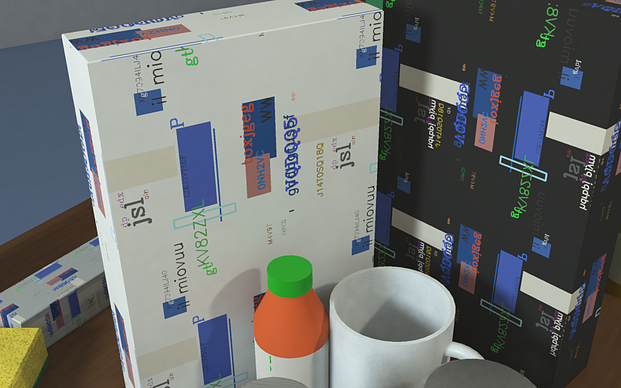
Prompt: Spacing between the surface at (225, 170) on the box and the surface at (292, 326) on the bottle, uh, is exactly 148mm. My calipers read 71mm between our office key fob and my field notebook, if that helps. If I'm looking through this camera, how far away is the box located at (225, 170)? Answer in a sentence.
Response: The camera is 622mm from the box located at (225, 170).

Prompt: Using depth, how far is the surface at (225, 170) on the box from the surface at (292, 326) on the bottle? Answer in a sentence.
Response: The stated value is 148mm.

